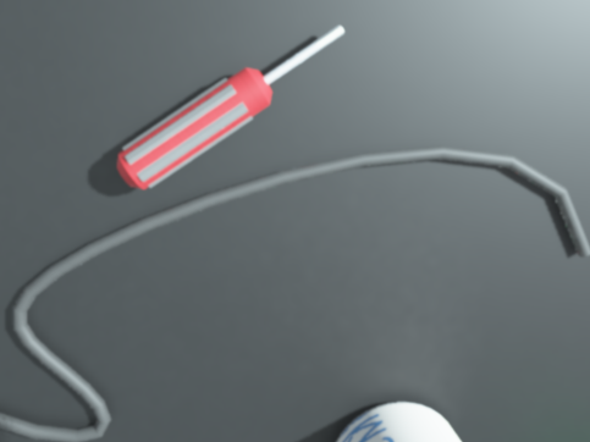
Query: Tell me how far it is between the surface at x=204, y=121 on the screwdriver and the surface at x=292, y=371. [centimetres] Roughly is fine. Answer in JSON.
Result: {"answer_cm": 11}
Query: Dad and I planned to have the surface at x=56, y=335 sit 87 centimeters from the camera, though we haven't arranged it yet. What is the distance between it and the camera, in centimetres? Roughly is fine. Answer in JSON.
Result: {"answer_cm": 22}
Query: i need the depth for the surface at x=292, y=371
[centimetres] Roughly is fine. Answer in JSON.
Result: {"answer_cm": 24}
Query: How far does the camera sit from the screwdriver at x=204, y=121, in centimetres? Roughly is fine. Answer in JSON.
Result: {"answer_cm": 19}
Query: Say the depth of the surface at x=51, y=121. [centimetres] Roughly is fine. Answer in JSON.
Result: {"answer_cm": 20}
